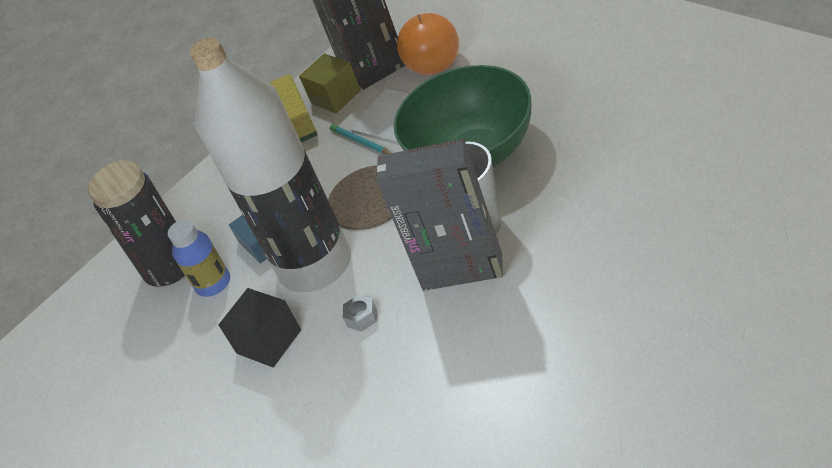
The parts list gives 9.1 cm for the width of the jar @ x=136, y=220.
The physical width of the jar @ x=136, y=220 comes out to 9.1 cm.
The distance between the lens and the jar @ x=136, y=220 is 173.2 cm.
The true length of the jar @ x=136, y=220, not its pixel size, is 21.5 cm.
